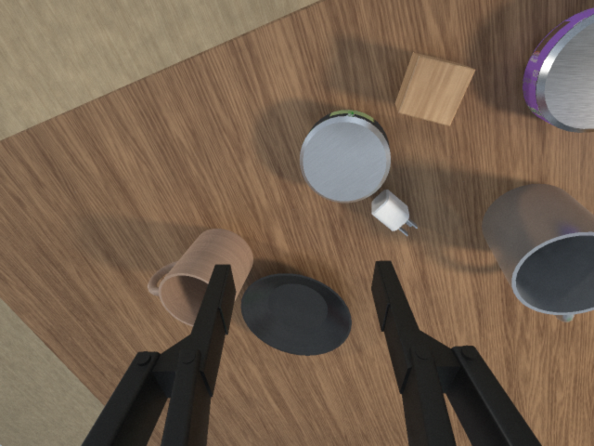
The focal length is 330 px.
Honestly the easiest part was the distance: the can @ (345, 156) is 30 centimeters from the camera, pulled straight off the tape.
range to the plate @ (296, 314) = 46.1 centimeters.
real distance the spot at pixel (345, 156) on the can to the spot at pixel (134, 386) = 24.7 centimeters.
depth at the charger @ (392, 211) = 32.2 centimeters.
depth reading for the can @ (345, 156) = 30 centimeters.
